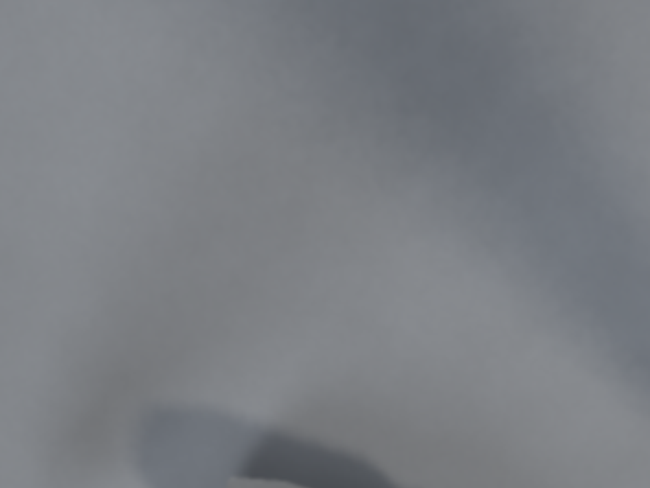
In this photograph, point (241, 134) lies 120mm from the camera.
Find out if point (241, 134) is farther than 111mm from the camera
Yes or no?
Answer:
yes
